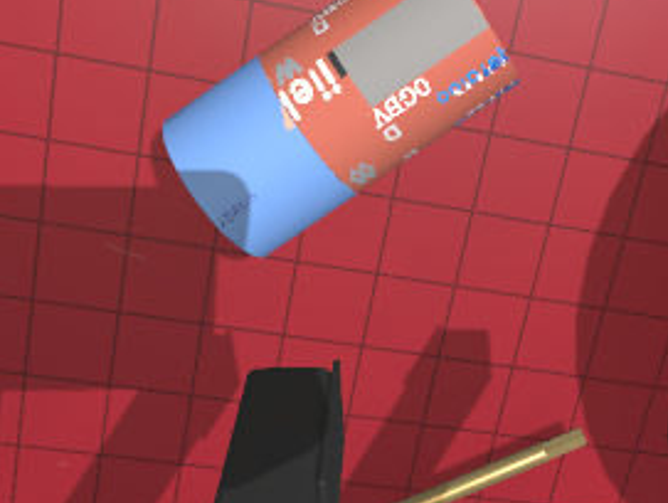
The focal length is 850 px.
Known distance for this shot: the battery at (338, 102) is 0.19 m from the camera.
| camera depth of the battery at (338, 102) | 0.19 m |
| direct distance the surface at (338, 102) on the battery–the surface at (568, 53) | 0.077 m |
